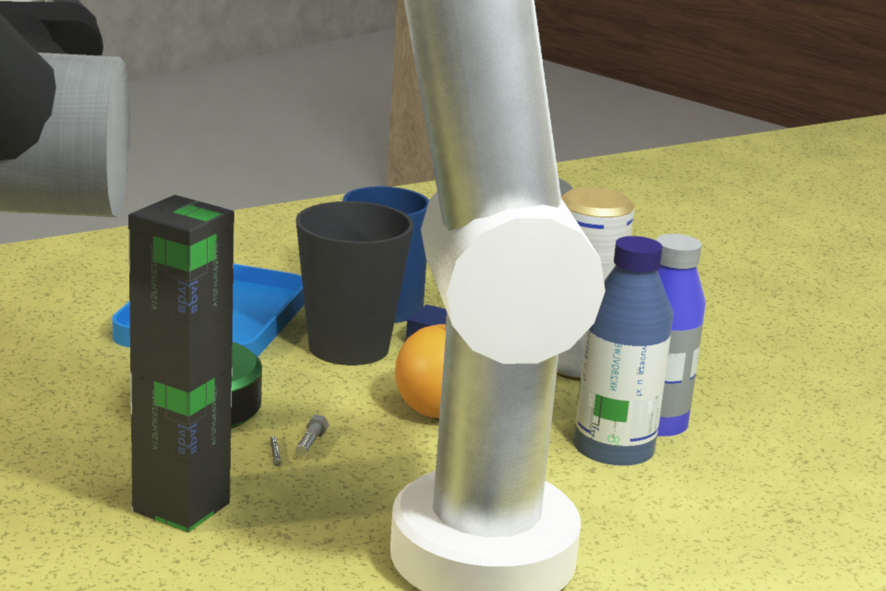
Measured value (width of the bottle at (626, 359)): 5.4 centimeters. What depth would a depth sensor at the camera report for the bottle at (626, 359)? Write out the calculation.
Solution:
Real span = 5.4 cm (from the question)
Edge pixels: (585, 345), (667, 356)
Span in pixels = √((667 - 585)² + (356 - 345)²) = 83 px
Focal length ≈ 1590 px
Distance from the camera = focal length · real span / span in pixels = 1590 · 5.4 / 83 = 103.4 cm
